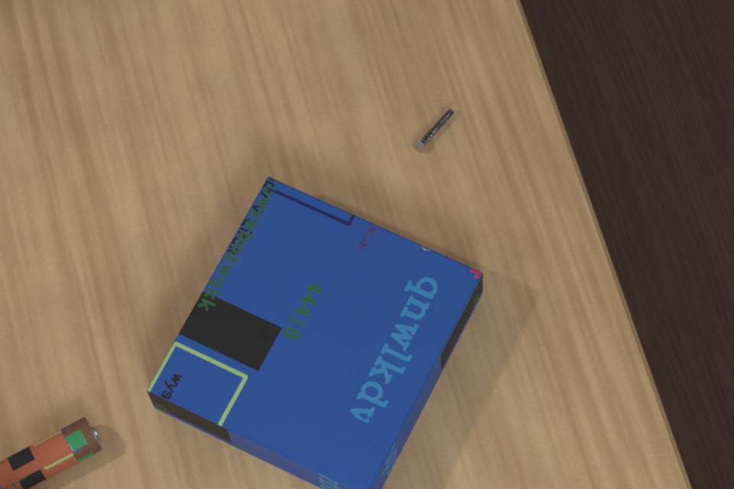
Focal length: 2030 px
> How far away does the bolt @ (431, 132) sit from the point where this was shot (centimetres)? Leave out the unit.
81.6
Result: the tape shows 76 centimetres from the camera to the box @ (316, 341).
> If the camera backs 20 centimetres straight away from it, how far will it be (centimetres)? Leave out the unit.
96
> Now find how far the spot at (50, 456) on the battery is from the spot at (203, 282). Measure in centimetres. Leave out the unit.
9.3
